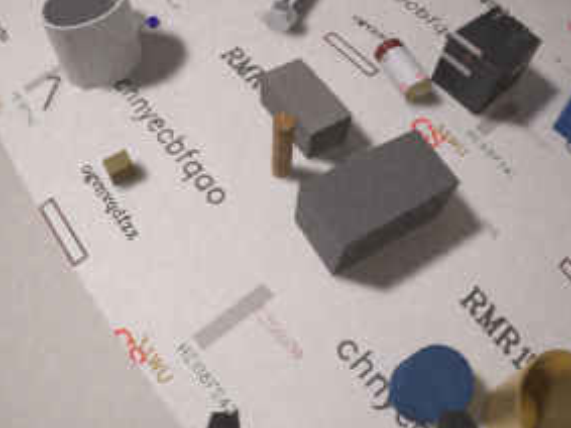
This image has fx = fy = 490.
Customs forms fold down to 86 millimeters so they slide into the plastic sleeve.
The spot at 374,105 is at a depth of 471 millimeters.
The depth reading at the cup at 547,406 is 325 millimeters.
